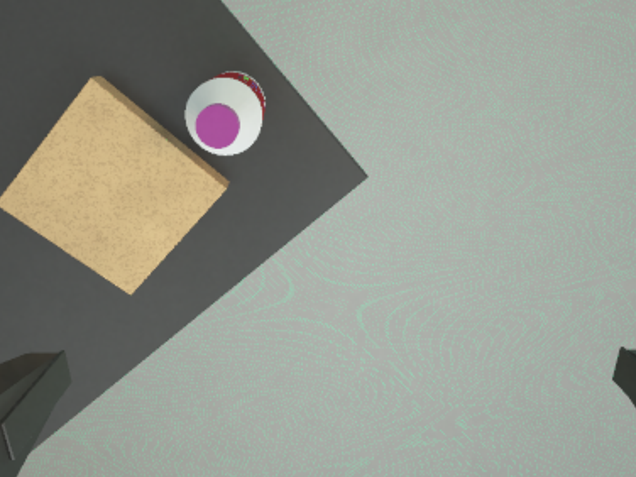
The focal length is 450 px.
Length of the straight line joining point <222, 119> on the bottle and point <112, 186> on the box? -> Straight line: 18.5 centimeters.
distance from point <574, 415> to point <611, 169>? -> Estimated: 105 centimeters.
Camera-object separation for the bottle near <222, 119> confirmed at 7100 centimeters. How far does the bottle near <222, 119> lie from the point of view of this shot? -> It looks closer to 31 centimeters, so I'd double-check that 7100 centimeters.
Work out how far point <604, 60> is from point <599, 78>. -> It comes to 5.4 centimeters.
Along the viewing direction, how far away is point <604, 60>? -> 134.8 centimeters, roughly.
